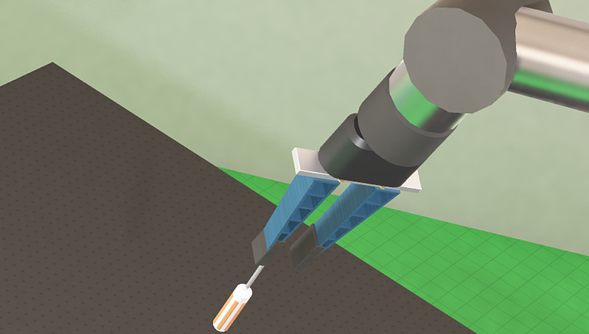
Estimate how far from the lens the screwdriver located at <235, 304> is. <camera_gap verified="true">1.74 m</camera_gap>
1.74 m.
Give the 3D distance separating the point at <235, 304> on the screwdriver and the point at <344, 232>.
0.13 m.
